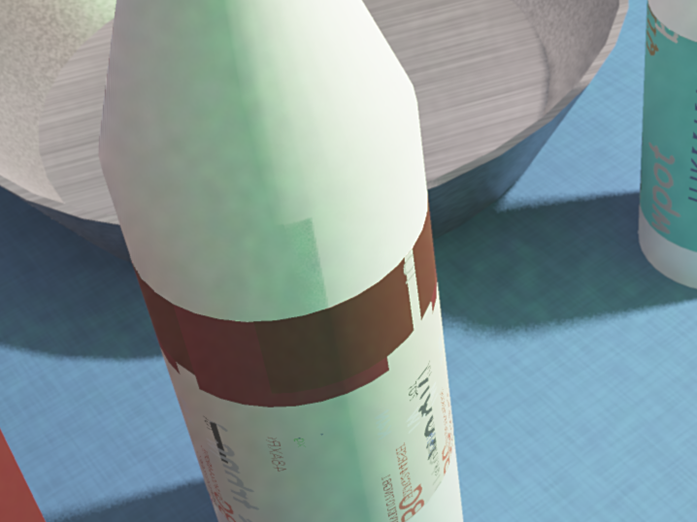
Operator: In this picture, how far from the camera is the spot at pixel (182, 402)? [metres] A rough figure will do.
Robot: approximately 0.28 m
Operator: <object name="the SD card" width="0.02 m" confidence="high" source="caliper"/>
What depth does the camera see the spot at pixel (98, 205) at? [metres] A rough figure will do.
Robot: approximately 0.44 m
